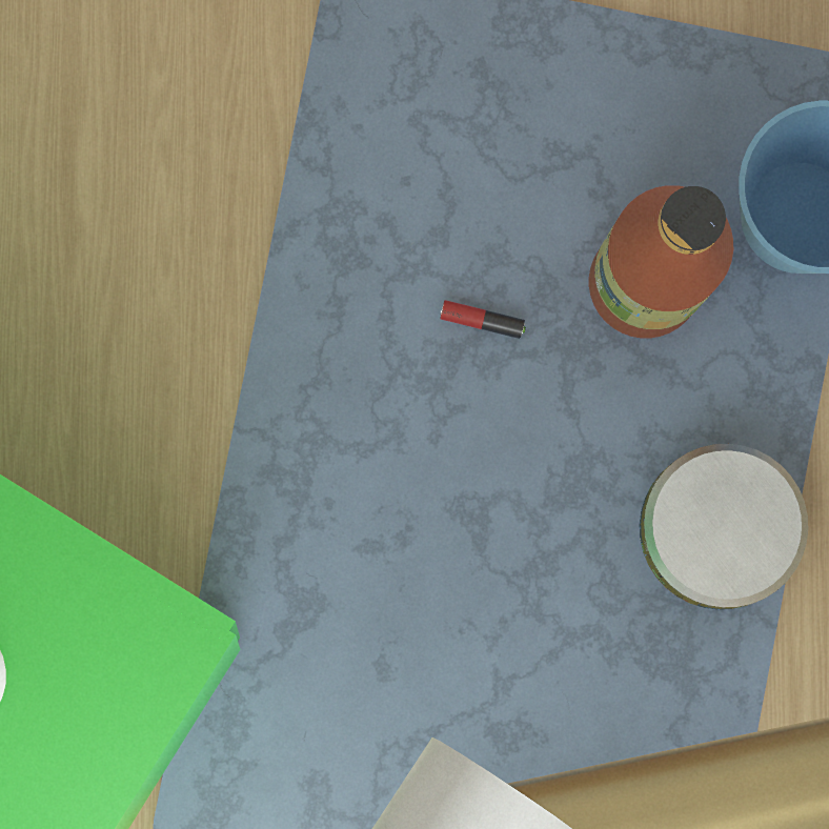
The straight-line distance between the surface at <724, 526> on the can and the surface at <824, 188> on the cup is 0.19 m.
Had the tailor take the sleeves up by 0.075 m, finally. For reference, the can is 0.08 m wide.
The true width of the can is 0.08 m.
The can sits 1.78 m from the camera.
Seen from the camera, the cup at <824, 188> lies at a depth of 1.82 m.
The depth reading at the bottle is 1.66 m.
